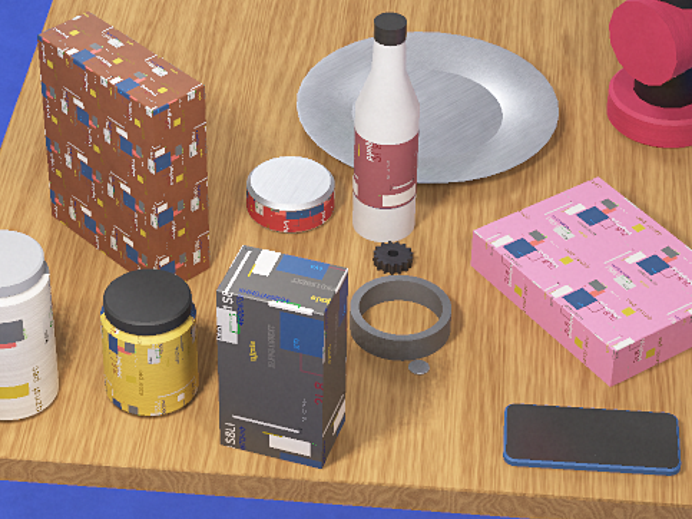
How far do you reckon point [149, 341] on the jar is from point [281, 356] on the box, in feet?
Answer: 0.4
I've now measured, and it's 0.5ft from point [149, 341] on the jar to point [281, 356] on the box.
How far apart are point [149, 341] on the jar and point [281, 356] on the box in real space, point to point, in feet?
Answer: 0.5
